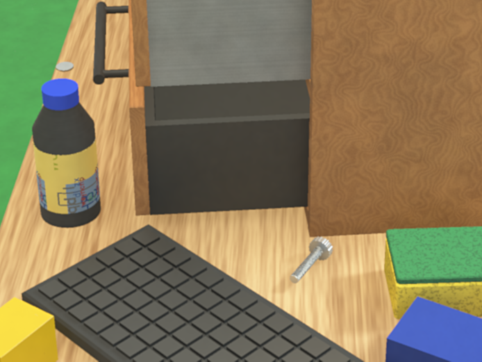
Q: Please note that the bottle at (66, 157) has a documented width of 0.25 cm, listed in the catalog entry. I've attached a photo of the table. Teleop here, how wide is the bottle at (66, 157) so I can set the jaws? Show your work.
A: 0.25 cm can't be right, so I'll go by the picture.
Depth ≈ 107.8 cm
Edge pixels: (34, 155), (96, 150)
Apparent size = √((96 − 34)² + (155 − 150)²) = 62 px
Focal length ≈ 1290 px
Physical size = depth × apparent size ÷ focal length = 107.8 × 62 ÷ 1290 = 5.2 cm
